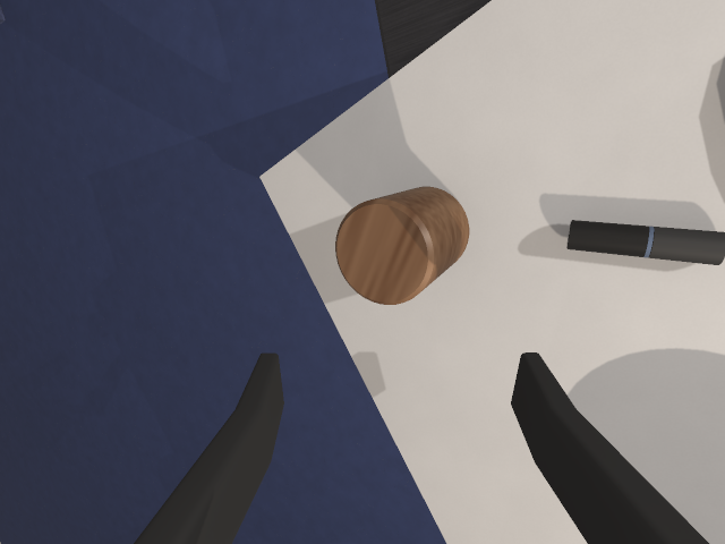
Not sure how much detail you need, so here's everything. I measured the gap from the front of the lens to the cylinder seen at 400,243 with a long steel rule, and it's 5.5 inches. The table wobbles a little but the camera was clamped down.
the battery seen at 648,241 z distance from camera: 5.5 inches
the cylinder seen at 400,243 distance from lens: 5.5 inches
